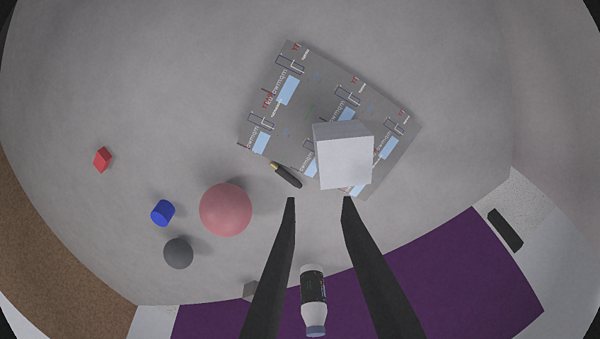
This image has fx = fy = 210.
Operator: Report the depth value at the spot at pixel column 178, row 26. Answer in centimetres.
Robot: 15.6 centimeters
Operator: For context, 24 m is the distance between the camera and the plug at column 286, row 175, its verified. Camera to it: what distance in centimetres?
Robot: 24 m can't be right. It looks like about 24.2 centimeters.
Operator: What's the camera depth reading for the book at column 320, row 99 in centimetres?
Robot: 19.2 centimeters
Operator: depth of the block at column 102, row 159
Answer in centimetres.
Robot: 21.1 centimeters
